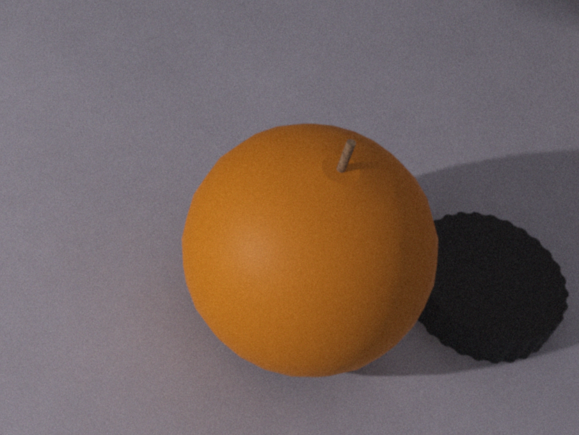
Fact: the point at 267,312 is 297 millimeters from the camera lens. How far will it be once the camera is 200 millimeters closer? 97 millimeters
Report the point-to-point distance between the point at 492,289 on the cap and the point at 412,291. 79 millimeters
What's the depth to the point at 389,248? 298 millimeters
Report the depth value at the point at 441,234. 389 millimeters
